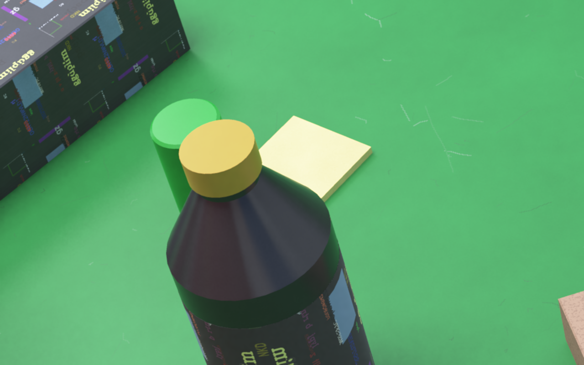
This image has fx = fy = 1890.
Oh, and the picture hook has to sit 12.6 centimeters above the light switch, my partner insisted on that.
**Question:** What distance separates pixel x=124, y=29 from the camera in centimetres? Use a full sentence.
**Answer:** In camera coordinates, pixel x=124, y=29 has a depth of 100.5 centimeters.

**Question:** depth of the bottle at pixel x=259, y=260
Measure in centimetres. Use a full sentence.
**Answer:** The bottle at pixel x=259, y=260 sits 73.3 centimeters from the camera.

